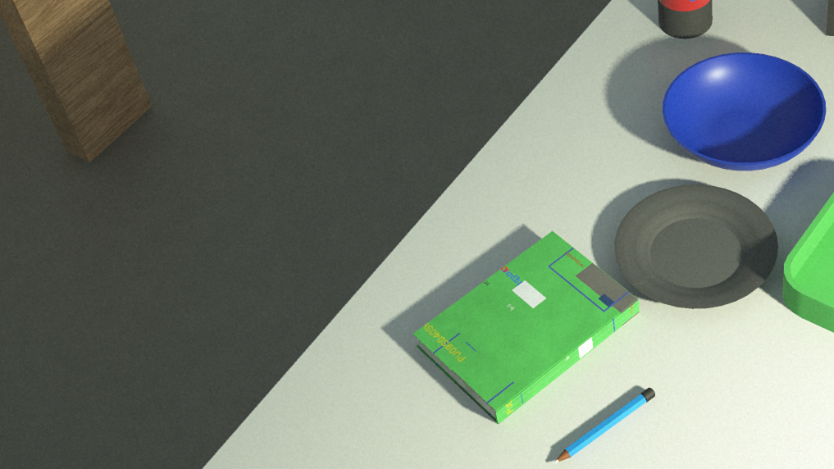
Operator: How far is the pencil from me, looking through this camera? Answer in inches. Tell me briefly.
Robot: In camera coordinates, the pencil has a depth of 46.8 inches.
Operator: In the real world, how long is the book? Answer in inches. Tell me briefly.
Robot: The true length of the book, not its pixel size, is 7 inches.
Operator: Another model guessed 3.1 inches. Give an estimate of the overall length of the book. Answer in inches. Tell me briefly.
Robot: The true length of the book, not its pixel size, is 7 inches.
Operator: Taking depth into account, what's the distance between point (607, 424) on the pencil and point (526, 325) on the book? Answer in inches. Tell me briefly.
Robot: The distance from point (607, 424) on the pencil to point (526, 325) on the book is 4.9 inches.
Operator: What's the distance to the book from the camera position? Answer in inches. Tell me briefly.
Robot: The distance from the camera to the book is 49.5 inches.
